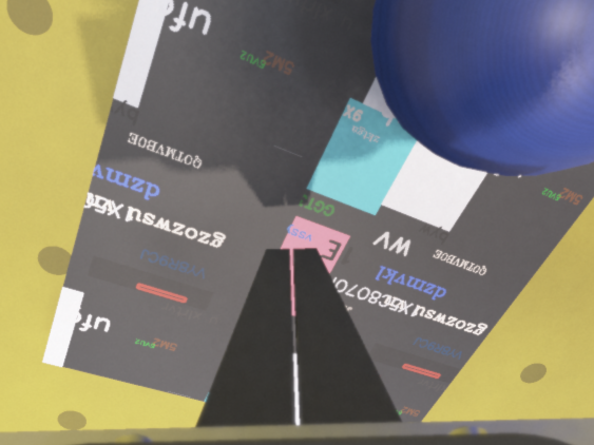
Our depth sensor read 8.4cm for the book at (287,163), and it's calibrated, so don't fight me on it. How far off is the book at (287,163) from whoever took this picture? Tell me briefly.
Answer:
I'll go with the given 8.4cm.
